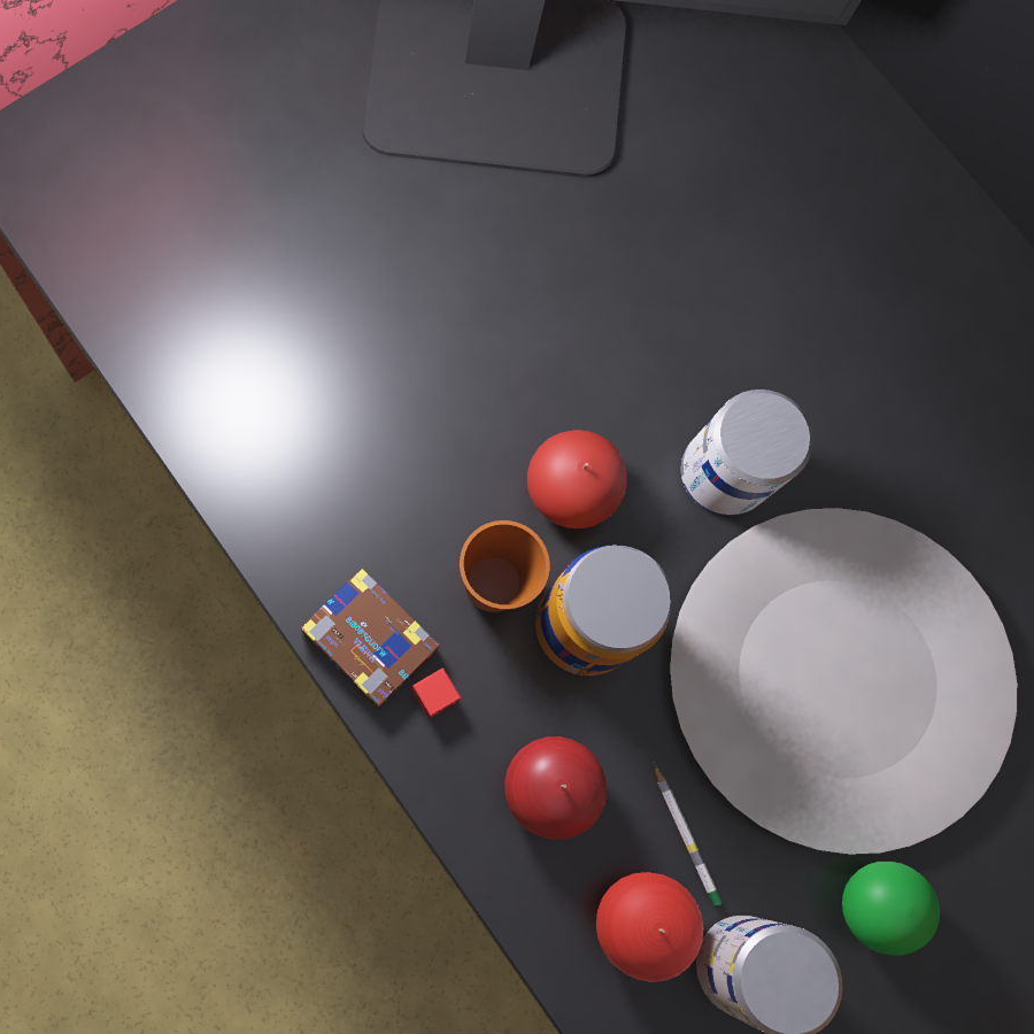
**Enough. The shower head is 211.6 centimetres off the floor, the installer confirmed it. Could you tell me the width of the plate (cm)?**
Maybe 26.7 centimetres.

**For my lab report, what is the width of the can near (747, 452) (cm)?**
Just about 6.9 centimetres.

